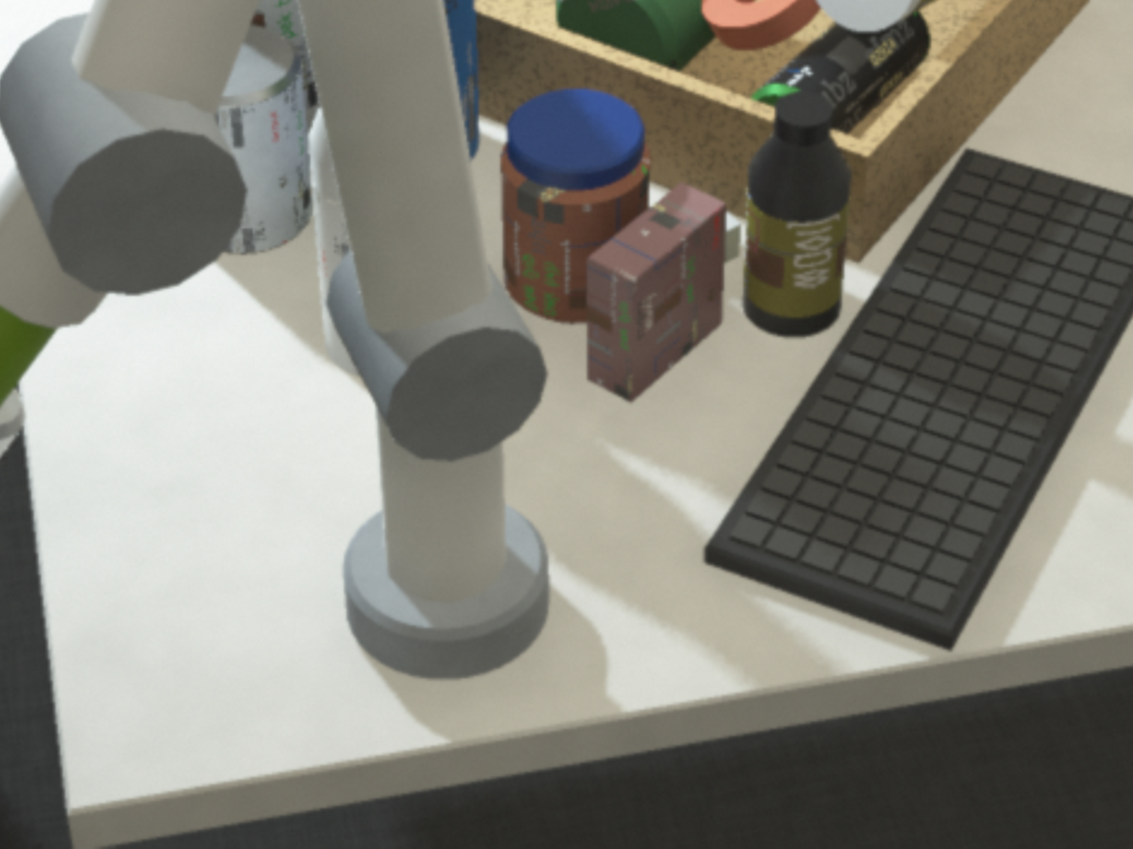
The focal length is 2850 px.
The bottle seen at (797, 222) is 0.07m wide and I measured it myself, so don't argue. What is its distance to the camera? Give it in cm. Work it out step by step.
Actual size ≈ 7.0 cm, as given
Opposite edges: (746, 211), (847, 218)
Apparent size = √((847 - 746)² + (218 - 211)²) = 101 px
Depth = focal length · actual size / apparent size = 2850 · 7.0 / 101 = 197.5 cm
